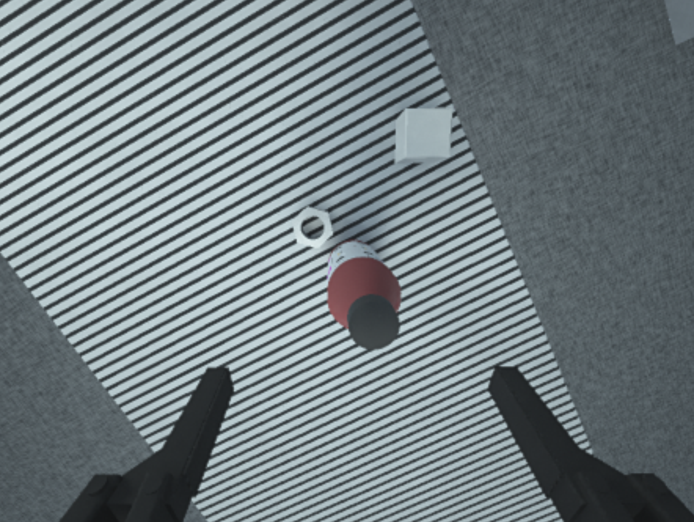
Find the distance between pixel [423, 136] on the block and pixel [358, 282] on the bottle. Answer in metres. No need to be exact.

0.16

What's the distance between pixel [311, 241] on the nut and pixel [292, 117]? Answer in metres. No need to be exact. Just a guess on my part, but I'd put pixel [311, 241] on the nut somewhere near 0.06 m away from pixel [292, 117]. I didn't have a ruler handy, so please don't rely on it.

0.13

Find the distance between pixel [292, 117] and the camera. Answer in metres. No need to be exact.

0.29

